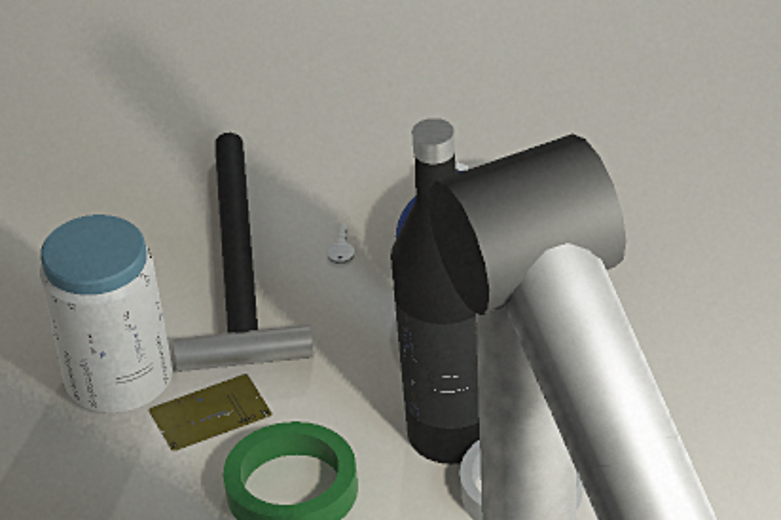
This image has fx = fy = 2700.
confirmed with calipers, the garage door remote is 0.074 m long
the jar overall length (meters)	0.16
